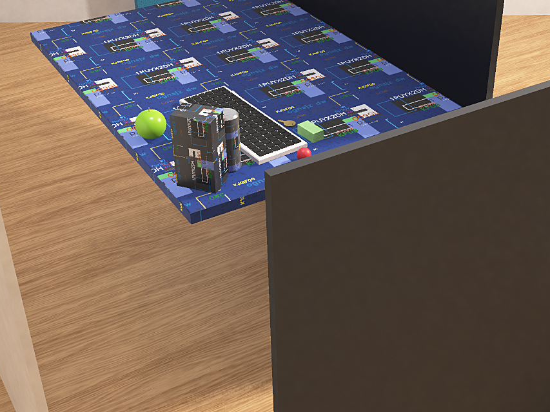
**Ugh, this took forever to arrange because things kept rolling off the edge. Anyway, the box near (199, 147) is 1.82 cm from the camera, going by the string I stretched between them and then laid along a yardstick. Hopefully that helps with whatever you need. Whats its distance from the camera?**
I think there's been a mix-up: it looks like 1.82 m, not 1.82 cm.

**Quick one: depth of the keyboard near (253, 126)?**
2.08 m

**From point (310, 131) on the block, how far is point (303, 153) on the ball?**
0.1 m

